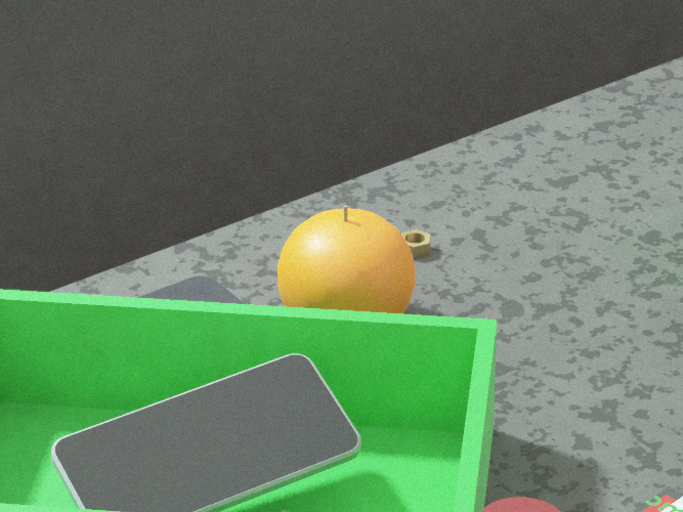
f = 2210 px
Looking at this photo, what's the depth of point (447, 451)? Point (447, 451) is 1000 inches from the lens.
It looks closer to 48.9 inches, so I'd double-check that 1000 inches.
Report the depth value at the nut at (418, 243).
55.9 inches
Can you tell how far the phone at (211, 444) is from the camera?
46.1 inches
